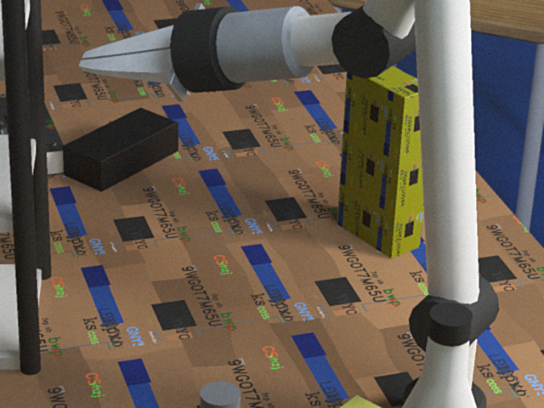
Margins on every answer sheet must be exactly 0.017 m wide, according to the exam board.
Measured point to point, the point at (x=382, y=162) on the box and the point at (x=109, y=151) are 0.31 m apart.
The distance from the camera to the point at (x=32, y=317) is 1.4 m.
